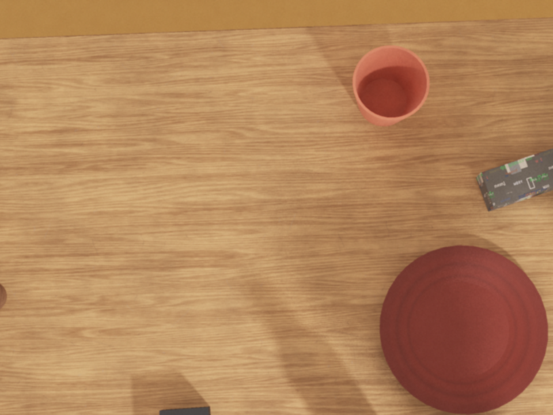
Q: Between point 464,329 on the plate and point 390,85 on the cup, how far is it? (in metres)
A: It's about 0.31 metres.
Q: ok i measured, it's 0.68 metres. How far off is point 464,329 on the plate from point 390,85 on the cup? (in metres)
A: You said it's 0.68 metres.
